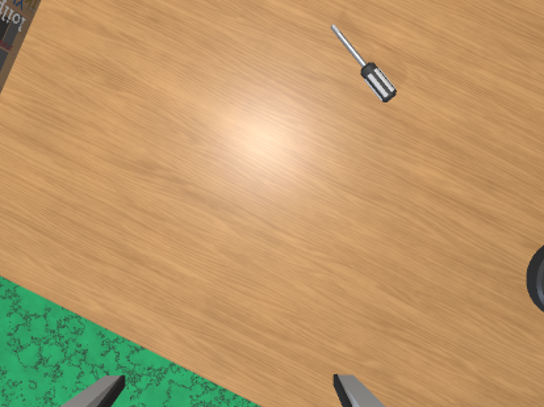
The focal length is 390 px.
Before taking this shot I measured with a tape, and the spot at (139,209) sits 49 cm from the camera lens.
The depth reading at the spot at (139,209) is 49 cm.
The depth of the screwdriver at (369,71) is 46.6 cm.
